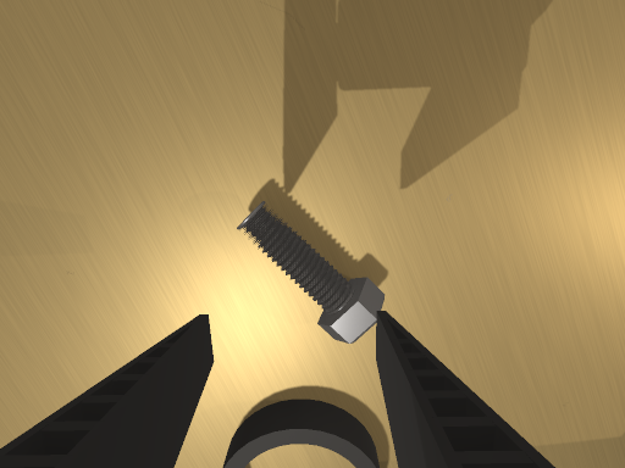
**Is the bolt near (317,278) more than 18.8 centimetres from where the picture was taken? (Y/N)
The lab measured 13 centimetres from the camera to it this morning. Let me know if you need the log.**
N

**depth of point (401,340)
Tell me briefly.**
The distance between the lens and point (401,340) is 6.5 centimetres.

